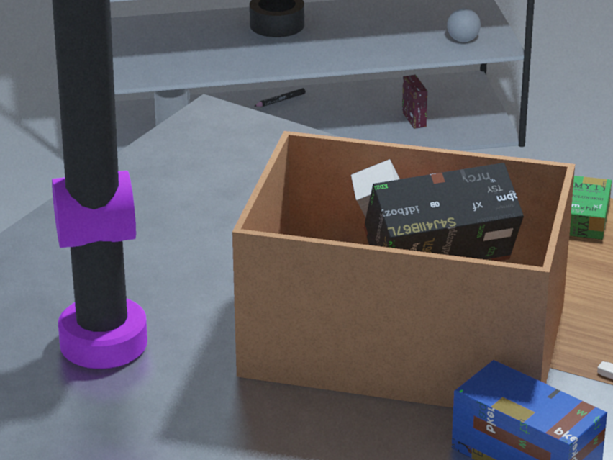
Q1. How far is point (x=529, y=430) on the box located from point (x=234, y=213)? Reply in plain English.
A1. A string stretched from point (x=529, y=430) on the box to point (x=234, y=213) would measure 0.56 metres.

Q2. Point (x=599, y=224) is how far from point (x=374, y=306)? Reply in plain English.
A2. As the crow flies, point (x=374, y=306) to point (x=599, y=224) is 0.39 metres.

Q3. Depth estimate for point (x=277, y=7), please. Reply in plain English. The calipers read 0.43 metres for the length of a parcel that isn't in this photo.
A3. Point (x=277, y=7) is at a depth of 3.86 metres.

